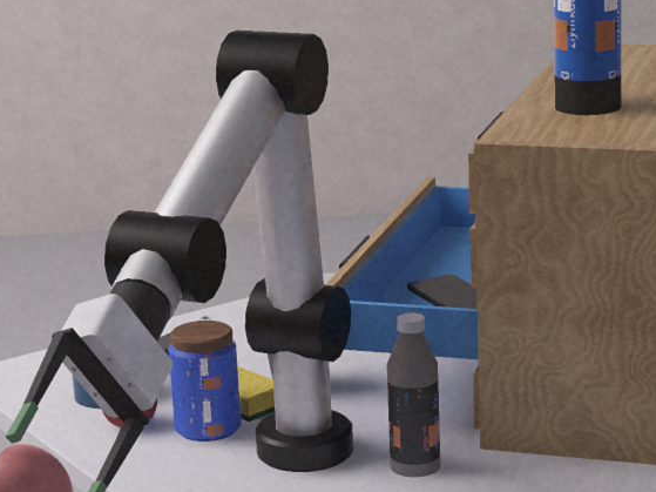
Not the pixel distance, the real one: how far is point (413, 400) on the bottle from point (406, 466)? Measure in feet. 0.3 feet
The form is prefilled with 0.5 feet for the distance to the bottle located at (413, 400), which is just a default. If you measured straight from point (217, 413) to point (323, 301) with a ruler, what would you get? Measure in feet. 0.7 feet
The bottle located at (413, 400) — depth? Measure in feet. 6.7 feet
